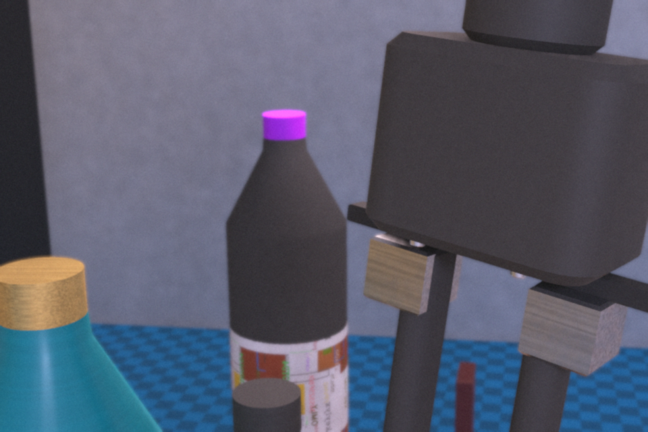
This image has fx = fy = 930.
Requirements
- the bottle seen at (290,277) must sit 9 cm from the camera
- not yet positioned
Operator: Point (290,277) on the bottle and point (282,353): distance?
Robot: 5.7 cm
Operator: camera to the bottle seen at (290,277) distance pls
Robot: 63.8 cm
